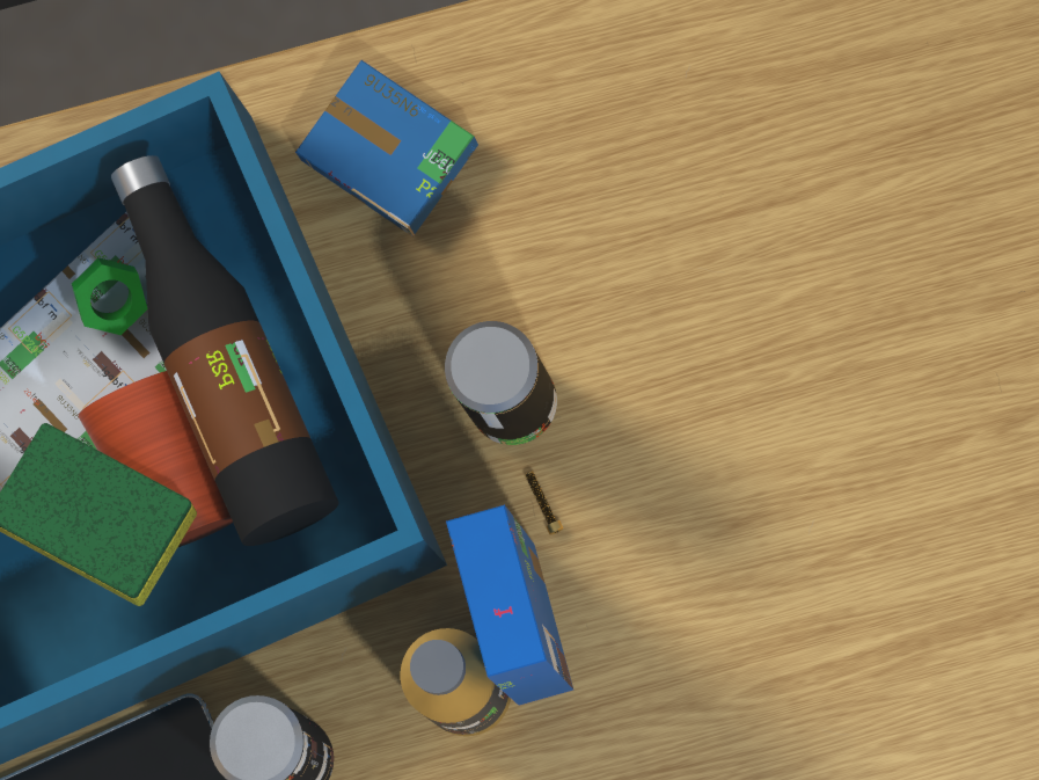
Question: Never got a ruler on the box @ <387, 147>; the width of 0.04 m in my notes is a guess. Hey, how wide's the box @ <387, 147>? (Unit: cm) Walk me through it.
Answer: Depth ≈ 267.7 cm
Endpoints: (328, 107), (446, 188)
Size in pixels = sqrt((446 - 328)^2 + (188 - 107)^2) = 143 px
Focal length ≈ 4480 px
True size = depth * size in pixels / focal length = 267.7 * 143 / 4480 = 8.5 cm
